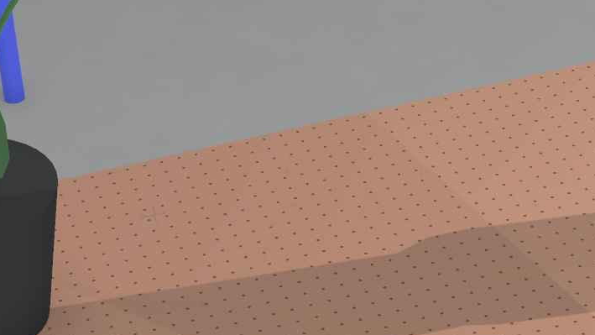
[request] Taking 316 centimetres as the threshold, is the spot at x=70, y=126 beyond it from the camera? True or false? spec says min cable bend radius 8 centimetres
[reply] false
